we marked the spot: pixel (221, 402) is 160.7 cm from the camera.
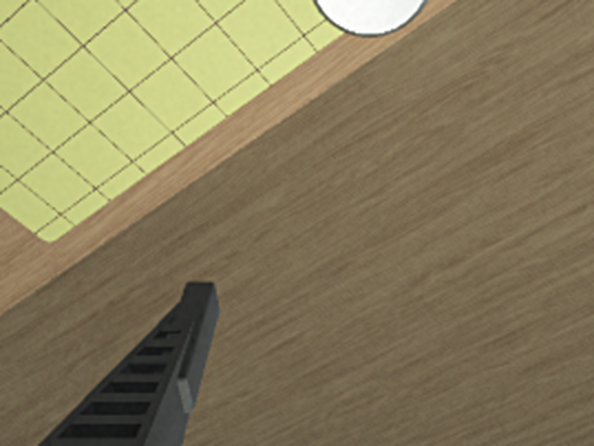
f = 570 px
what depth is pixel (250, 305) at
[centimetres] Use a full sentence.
The camera sees pixel (250, 305) at a depth of 138.4 cm.

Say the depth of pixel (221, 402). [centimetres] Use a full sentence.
The camera sees pixel (221, 402) at a depth of 160.7 cm.

